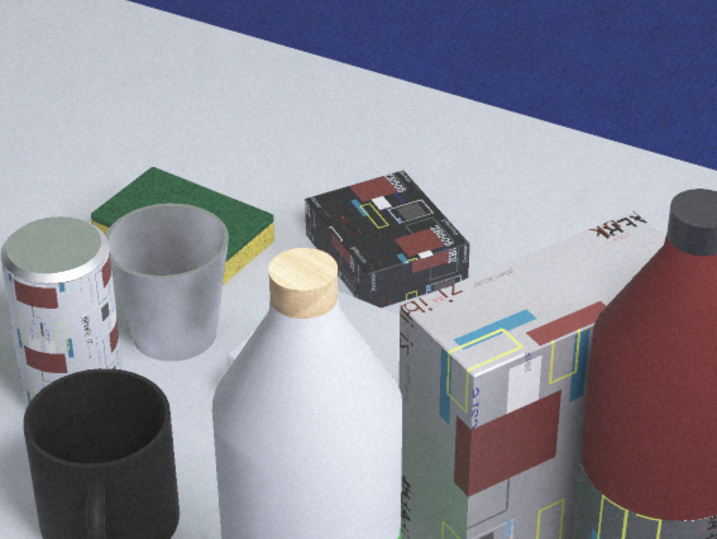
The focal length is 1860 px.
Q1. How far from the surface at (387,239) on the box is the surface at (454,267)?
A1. around 0.05 m

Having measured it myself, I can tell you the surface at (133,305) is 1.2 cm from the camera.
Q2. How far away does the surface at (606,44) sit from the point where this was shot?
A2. around 2.951 m

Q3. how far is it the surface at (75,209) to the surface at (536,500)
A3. around 0.528 m

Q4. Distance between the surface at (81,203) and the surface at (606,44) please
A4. around 1.706 m

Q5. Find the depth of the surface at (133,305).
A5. It looks closer to 1.209 m, so I'd double-check that 1.2 cm.

